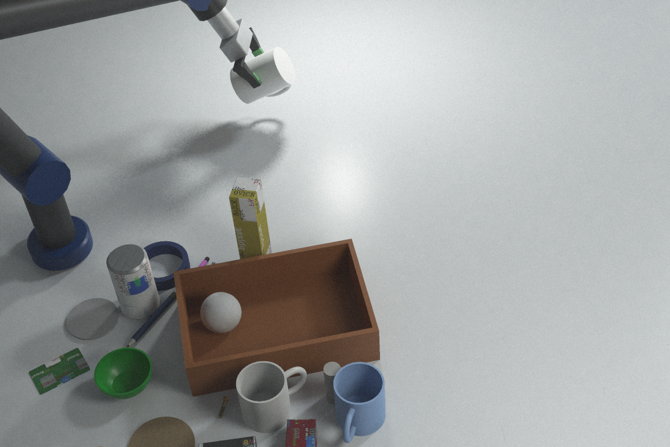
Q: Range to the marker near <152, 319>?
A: About 1.65 m
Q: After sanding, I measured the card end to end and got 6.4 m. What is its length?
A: That 6.4 m doesn't fit this picture. I'd estimate 0.09 m.
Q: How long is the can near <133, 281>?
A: About 0.13 m
